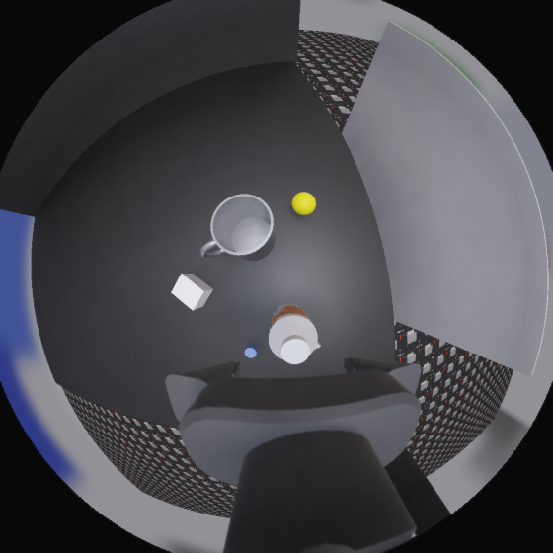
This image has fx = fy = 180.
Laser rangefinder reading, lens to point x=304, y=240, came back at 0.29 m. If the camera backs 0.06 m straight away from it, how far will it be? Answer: 0.35 m
